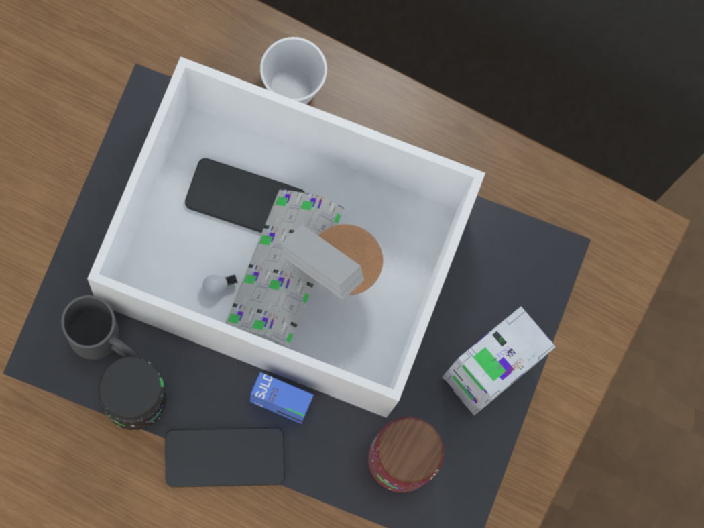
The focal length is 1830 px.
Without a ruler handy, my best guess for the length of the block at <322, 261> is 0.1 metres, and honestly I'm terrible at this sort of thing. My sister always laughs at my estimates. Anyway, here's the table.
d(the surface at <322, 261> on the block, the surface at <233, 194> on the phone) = 0.22 metres
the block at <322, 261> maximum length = 0.11 metres
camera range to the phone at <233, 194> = 2.39 metres
